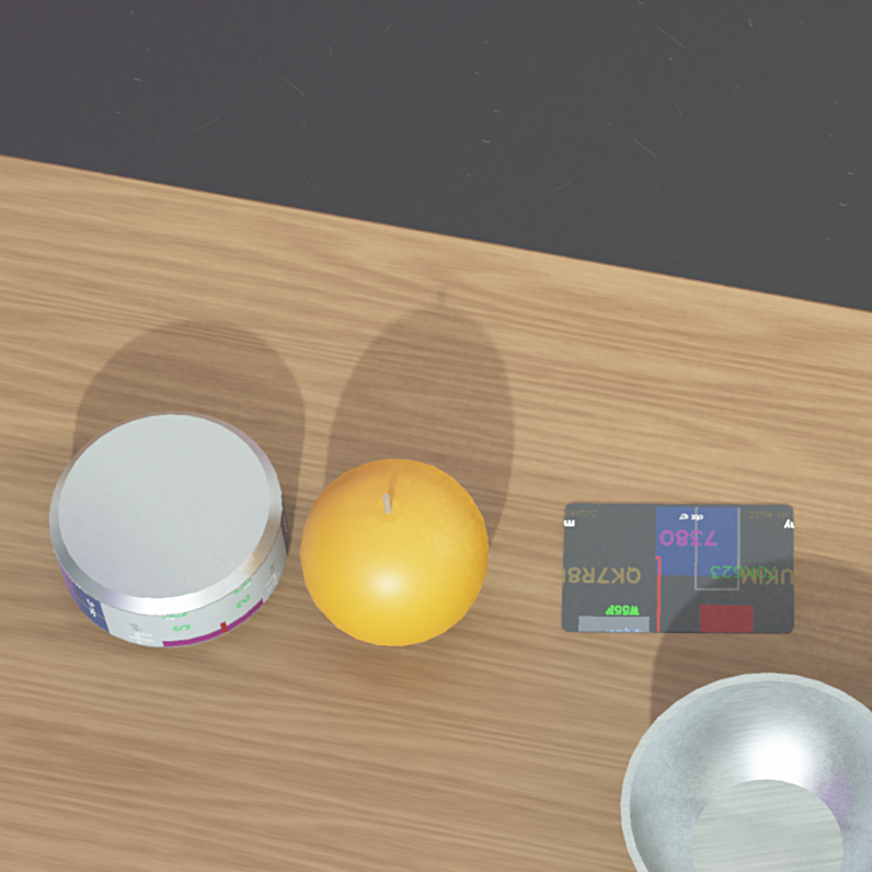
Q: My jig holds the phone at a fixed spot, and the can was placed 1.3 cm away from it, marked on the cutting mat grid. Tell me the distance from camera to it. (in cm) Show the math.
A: 1.3 cm can't be right, so I'll go by the picture.
Physical span ≈ 8.4 cm
Edge pixels: (57, 557), (283, 501)
Apparent span = √((283 - 57)² + (557 - 501)²) = 233 px
Focal length ≈ 3550 px
Distance from the camera = focal length × physical span / apparent span = 3550 × 8.4 / 233 = 128.0 cm
